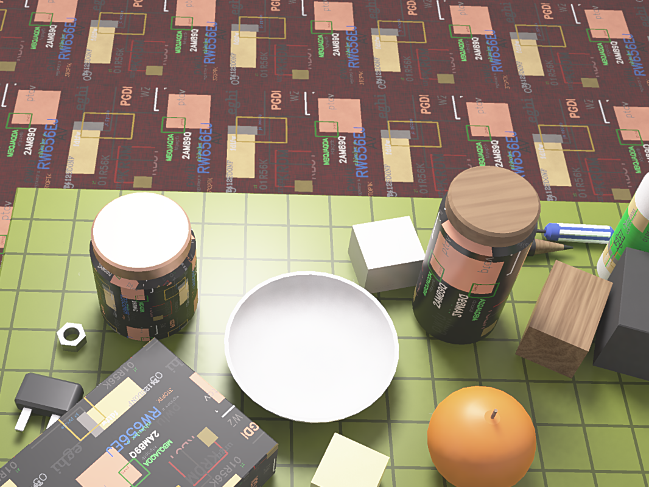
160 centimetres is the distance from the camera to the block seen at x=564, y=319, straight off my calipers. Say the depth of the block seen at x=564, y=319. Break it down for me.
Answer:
Distance ≈ 160.0 cm (as stated)
There's nothing to calculate: the depth is 160.0 cm.
